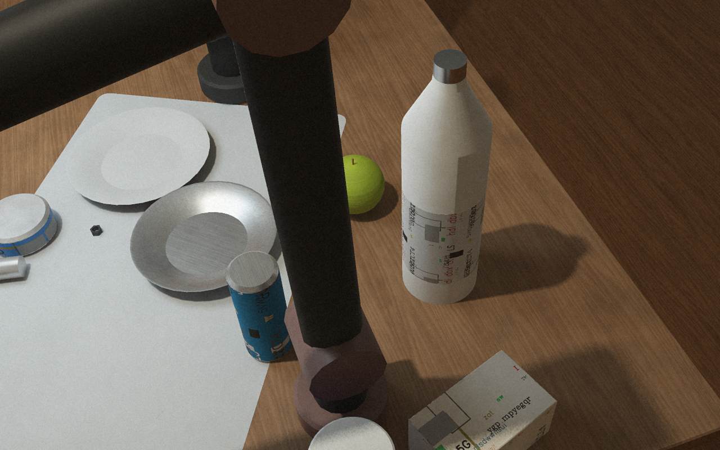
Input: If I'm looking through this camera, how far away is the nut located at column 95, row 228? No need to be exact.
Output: 38 inches
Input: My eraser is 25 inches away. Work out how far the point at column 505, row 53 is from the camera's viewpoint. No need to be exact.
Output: 97 inches
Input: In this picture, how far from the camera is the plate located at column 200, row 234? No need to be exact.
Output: 38 inches
